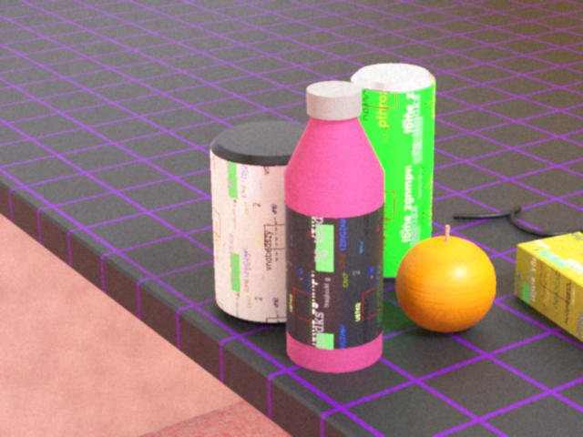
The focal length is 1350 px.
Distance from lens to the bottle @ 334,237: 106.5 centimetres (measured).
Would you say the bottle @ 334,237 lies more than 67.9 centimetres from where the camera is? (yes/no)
yes
